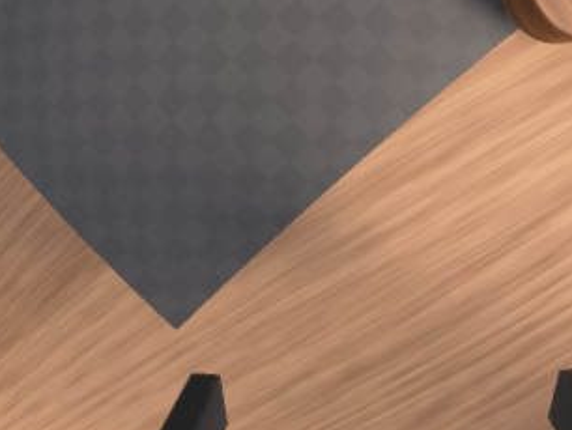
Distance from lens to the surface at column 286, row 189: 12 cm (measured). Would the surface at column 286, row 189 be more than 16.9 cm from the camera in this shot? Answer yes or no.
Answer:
no
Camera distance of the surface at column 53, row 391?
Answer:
14.7 cm.
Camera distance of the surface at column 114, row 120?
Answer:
The camera is 12 cm from the surface at column 114, row 120.
